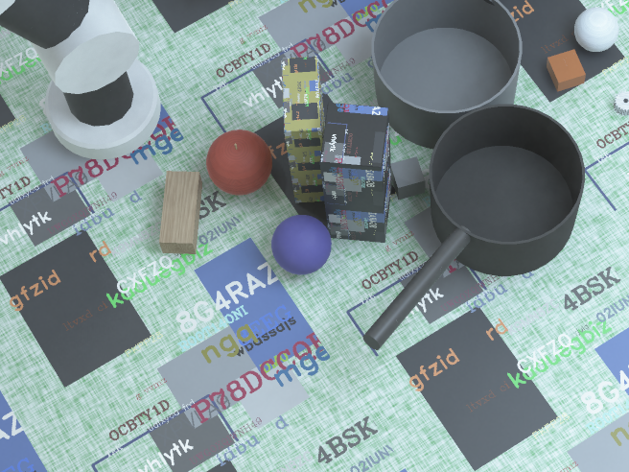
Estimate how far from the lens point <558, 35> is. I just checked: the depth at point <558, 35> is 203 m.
Roughly 203 centimetres. The 203 m figure must have the wrong number or unit.
